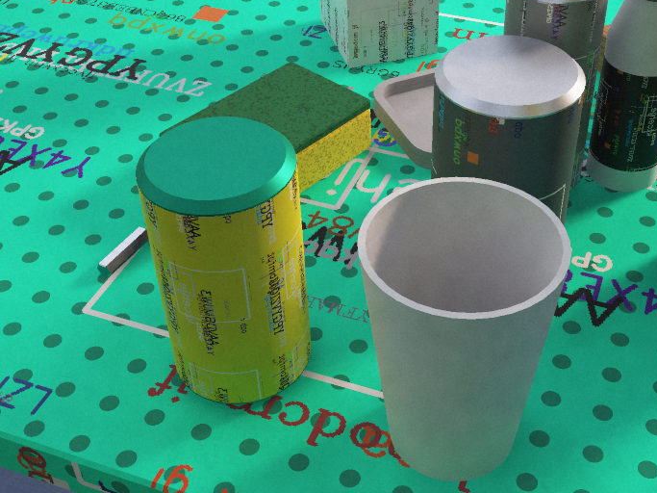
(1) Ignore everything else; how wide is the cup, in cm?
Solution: 7.1
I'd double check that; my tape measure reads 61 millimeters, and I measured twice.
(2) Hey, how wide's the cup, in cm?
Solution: 6.1
